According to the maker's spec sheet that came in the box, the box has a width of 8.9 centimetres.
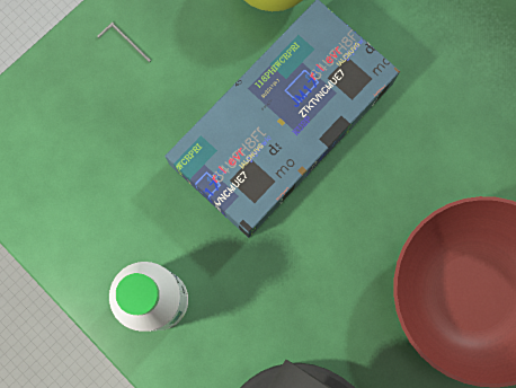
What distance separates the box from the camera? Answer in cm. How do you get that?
Actual span = 8.9 cm (as stated)
Endpoints: (241, 77), (325, 156)
Span in the image = sqrt((325 - 241)^2 + (156 - 77)^2) = 115 px
Focal length: about 710 px
Depth = focal length * actual span / span in the image = 710 * 8.9 / 115 = 54.9 cm
